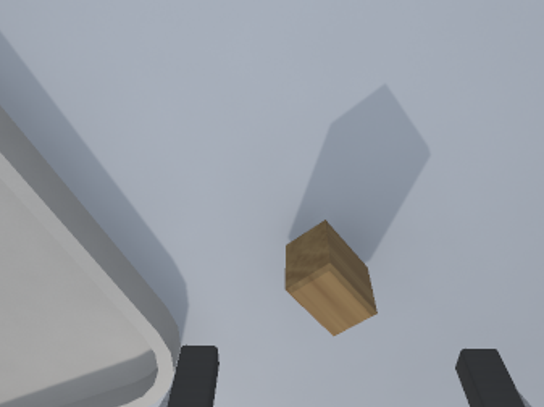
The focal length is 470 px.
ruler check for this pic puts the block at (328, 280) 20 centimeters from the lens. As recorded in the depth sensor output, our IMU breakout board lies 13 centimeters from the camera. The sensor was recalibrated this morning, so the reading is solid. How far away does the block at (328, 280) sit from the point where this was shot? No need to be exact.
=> That's 20 centimeters.
